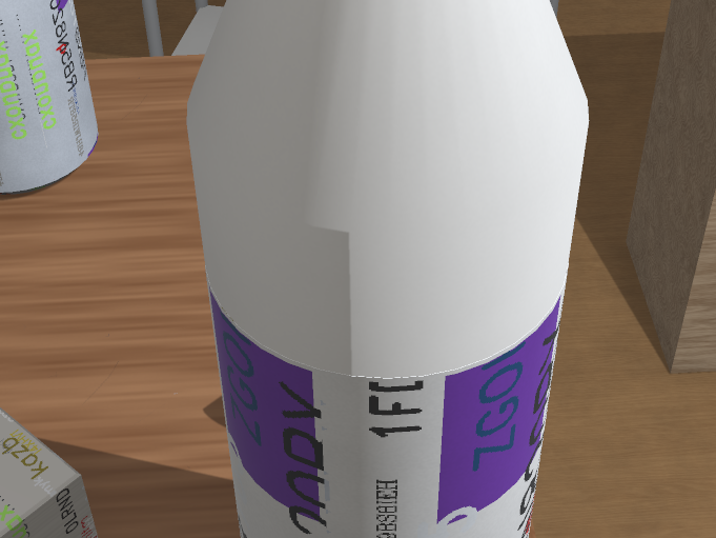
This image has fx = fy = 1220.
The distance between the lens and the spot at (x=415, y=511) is 257 mm.
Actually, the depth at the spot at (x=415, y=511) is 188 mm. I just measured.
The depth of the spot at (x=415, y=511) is 188 mm.
